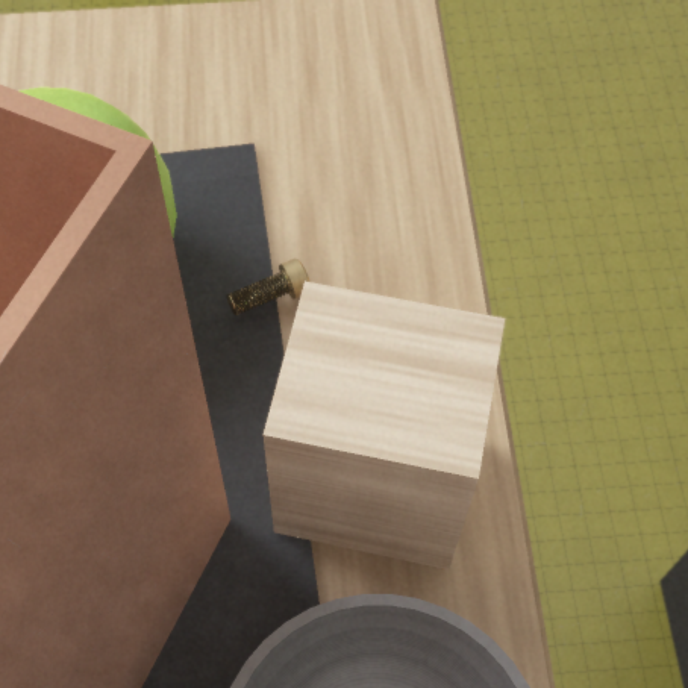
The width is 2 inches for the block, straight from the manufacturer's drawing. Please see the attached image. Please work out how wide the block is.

2 inches.

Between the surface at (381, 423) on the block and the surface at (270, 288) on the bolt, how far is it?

4 inches.

